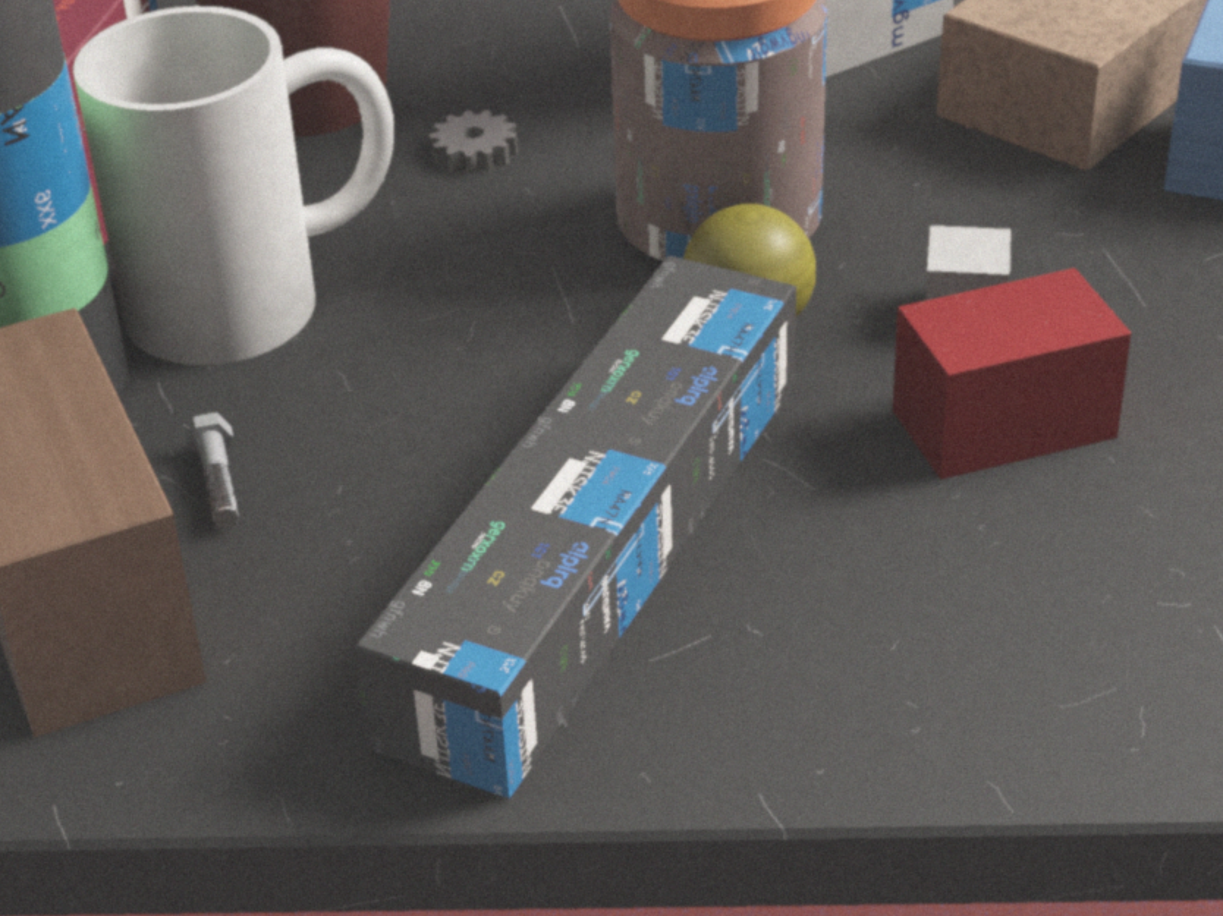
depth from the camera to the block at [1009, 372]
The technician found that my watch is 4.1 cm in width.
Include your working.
True size ≈ 7.0 cm
Opposite edges: (894, 399), (1127, 347)
Apparent size = √((1127 - 894)² + (399 - 347)²) = 239 px
Focal length ≈ 2340 px
Depth = focal length × true size / apparent size = 2340 × 7.0 / 239 = 68.5 cm
